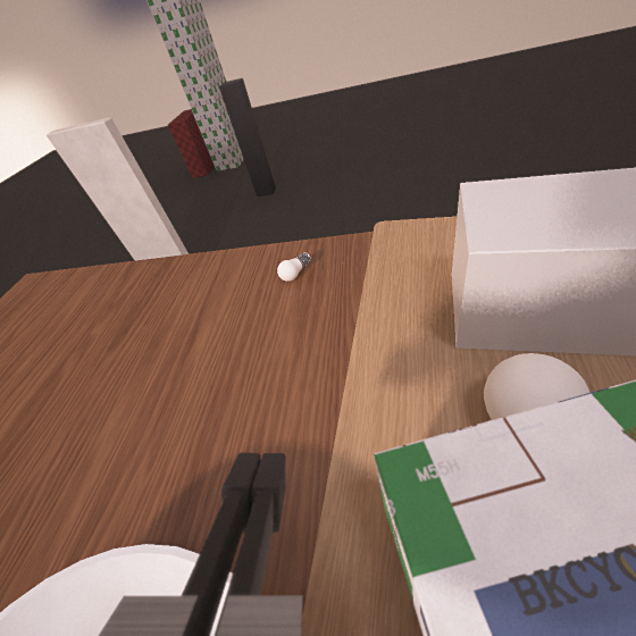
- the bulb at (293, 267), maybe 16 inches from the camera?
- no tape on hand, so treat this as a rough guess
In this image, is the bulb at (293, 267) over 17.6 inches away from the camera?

No.

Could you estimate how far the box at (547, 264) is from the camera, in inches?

About 6.8 inches.

